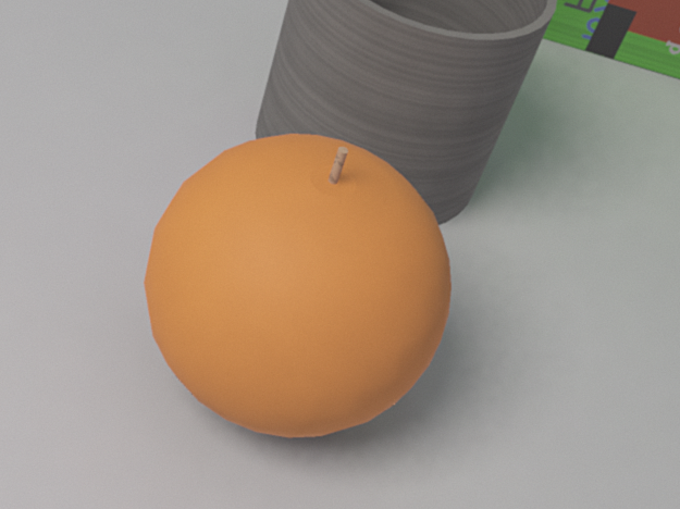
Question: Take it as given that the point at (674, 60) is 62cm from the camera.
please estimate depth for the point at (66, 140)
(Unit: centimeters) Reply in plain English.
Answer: It's 47.1 cm away.

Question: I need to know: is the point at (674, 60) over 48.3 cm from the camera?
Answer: yes

